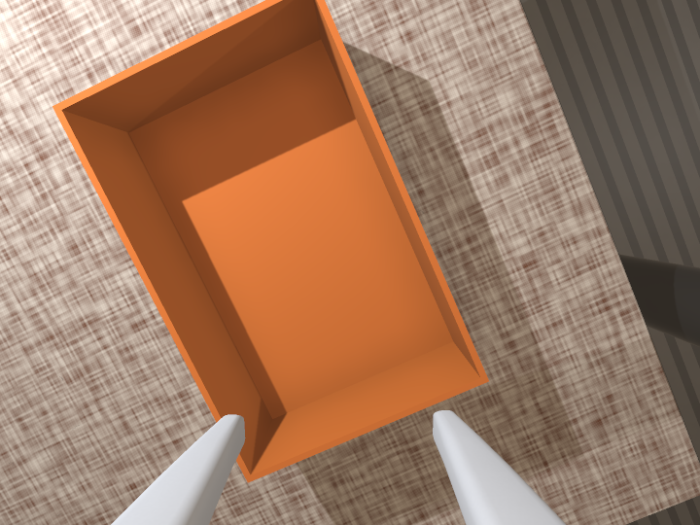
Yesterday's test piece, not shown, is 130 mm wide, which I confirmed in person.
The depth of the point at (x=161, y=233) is 349 mm.
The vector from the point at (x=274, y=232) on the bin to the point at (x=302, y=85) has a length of 131 mm.
